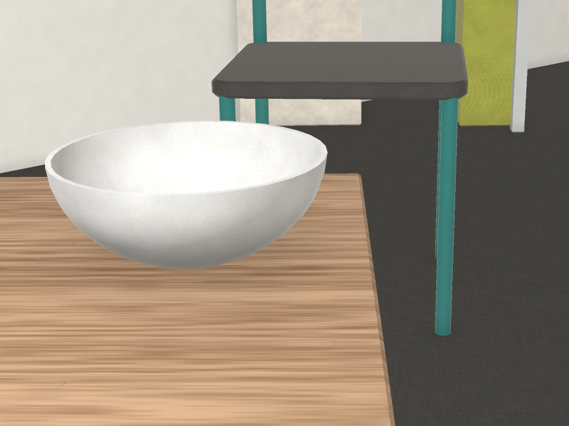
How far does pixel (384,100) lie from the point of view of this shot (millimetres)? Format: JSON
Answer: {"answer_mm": 3751}
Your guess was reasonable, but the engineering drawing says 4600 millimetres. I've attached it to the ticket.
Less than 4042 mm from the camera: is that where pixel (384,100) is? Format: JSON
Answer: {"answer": false}
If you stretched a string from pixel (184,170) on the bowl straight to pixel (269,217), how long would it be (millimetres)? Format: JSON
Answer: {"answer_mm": 155}
